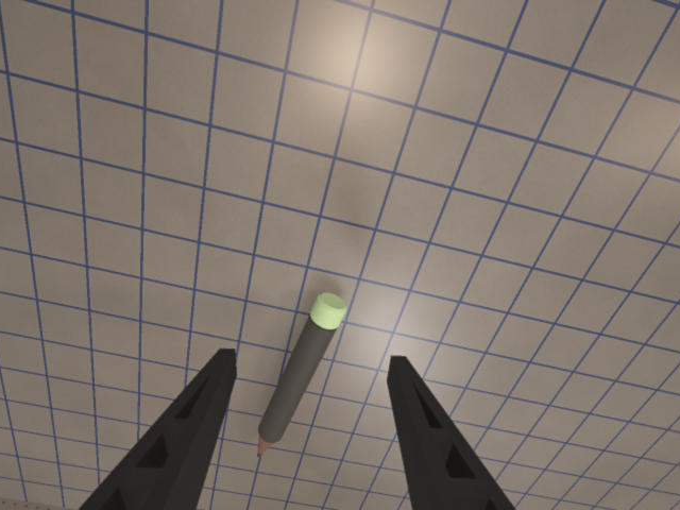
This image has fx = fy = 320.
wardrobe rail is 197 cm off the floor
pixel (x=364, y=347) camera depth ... 15 cm
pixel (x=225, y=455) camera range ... 17 cm
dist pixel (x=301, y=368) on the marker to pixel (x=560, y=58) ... 14 cm
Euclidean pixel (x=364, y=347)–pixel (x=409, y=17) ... 12 cm
